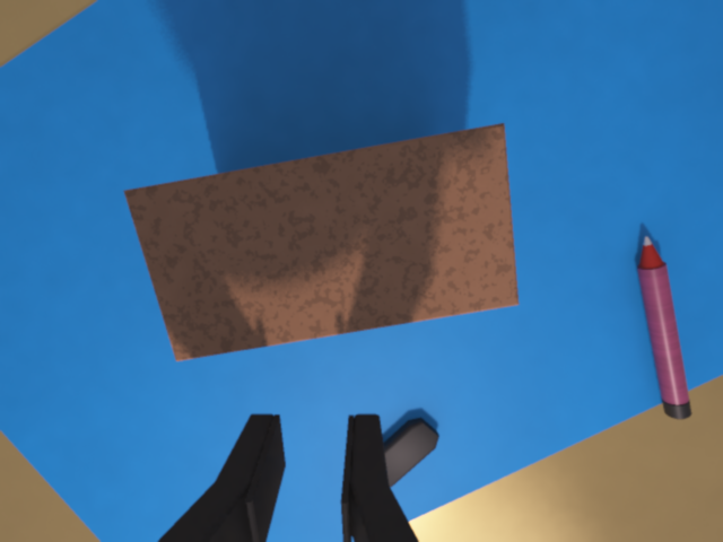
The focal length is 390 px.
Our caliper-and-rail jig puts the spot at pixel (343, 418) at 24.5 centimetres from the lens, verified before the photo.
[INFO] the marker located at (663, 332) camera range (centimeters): 22.1
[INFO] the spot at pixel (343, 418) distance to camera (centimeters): 24.5
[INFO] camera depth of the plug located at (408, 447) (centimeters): 24
